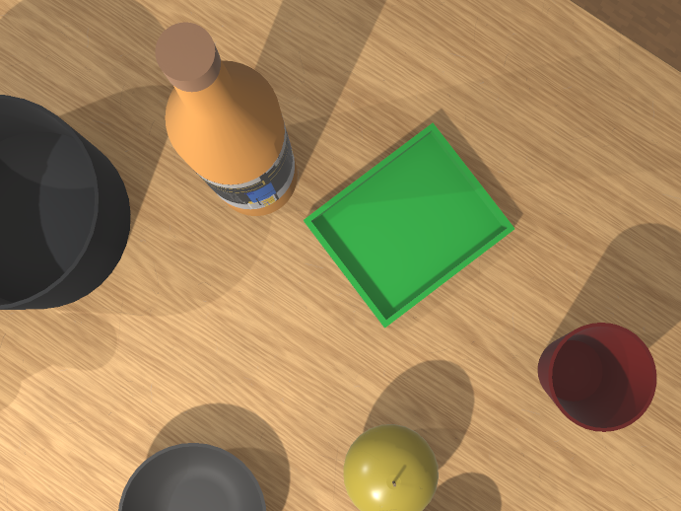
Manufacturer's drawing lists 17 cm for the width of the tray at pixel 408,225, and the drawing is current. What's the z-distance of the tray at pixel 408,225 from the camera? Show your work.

Actual size: about 17.0 cm (as stated)
Opposite edges: (344, 273), (473, 175)
Size in pixels = sqrt((473 - 344)^2 + (273 - 175)^2) = 162 px
Focal length: about 720 px
Distance from the camera = focal length * actual size / size in pixels = 720 * 17.0 / 162 = 75.6 cm
